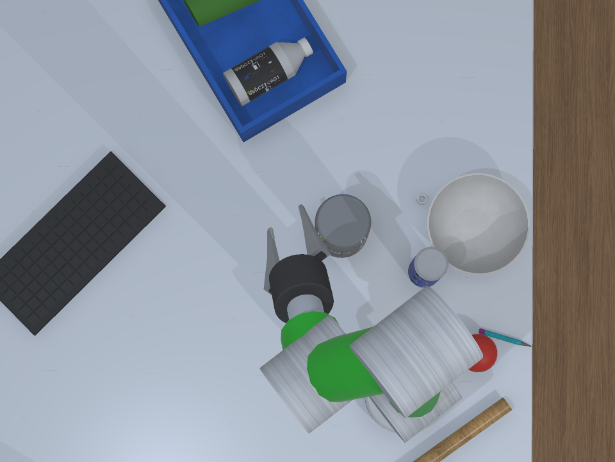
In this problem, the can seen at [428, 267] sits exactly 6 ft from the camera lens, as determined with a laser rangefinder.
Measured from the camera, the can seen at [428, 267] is 6 ft away.
